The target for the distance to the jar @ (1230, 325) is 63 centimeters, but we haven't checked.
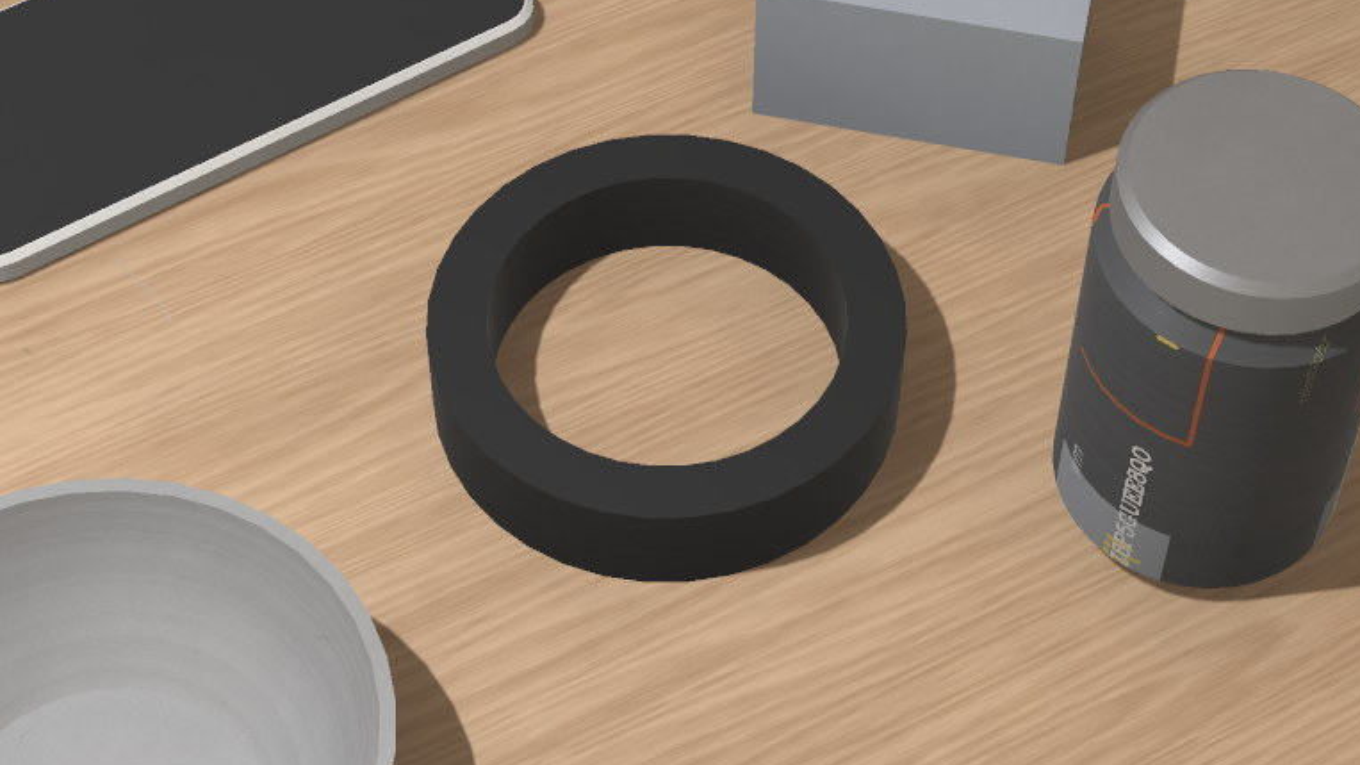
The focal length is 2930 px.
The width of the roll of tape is 10 centimeters.
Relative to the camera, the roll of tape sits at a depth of 59 centimeters.
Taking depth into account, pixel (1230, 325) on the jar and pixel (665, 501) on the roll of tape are 12 centimeters apart.
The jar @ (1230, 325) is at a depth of 54 centimeters.
